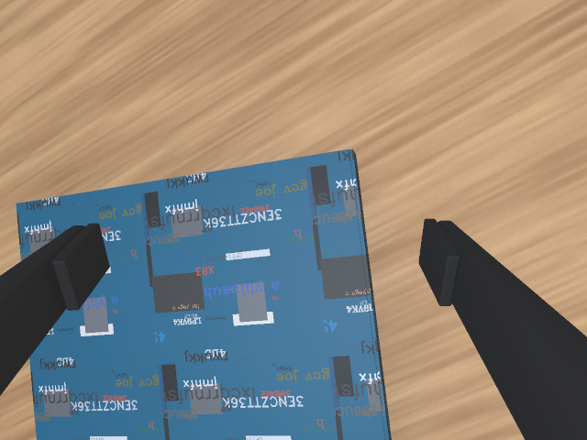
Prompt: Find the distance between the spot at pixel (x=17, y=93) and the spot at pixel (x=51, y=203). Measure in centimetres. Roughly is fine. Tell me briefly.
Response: Around 5 cm, point to point.

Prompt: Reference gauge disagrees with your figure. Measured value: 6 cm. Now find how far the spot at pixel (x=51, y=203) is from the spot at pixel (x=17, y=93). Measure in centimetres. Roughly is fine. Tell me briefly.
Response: 6 cm

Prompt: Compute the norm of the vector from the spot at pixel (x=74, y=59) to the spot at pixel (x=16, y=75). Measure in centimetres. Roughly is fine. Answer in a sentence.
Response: It comes to 3 cm.

